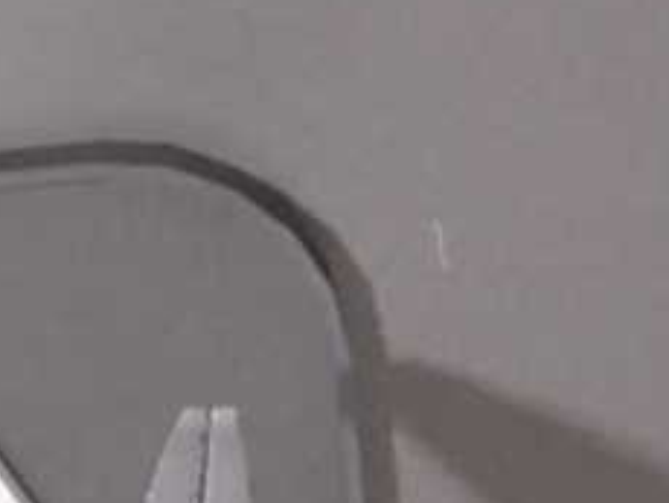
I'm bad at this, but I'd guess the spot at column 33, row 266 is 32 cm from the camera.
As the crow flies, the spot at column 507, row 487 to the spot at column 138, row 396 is 7.5 cm.
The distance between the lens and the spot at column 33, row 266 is 23.2 cm.
